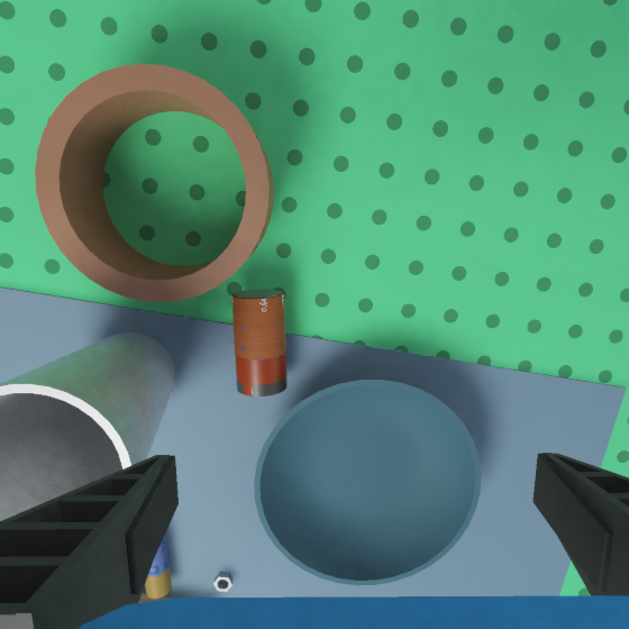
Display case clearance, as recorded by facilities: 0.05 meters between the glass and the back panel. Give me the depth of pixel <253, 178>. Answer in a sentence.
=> The camera sees pixel <253, 178> at a depth of 0.21 meters.
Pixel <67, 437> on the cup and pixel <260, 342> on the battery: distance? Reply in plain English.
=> Straight-line distance, pixel <67, 437> on the cup to pixel <260, 342> on the battery: 0.1 meters.
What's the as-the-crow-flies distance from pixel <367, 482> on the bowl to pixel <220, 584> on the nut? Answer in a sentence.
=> The straight-line distance between pixel <367, 482> on the bowl and pixel <220, 584> on the nut is 0.11 meters.
